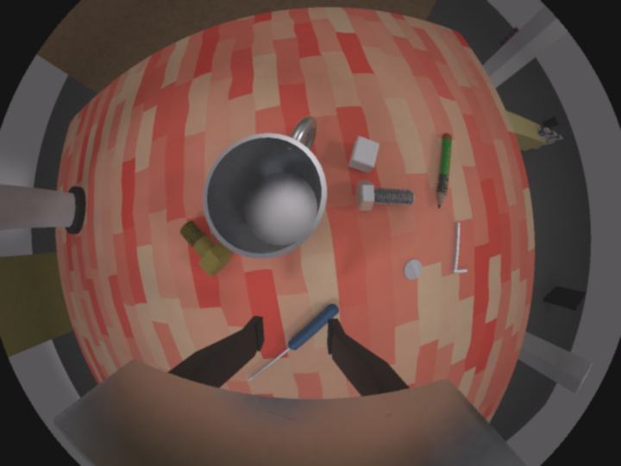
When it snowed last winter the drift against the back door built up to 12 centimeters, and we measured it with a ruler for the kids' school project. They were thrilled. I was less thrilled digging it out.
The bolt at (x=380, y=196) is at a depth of 18 centimeters.
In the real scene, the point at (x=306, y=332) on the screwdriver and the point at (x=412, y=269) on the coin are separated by 13 centimeters, point to point.
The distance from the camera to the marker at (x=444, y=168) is 19 centimeters.
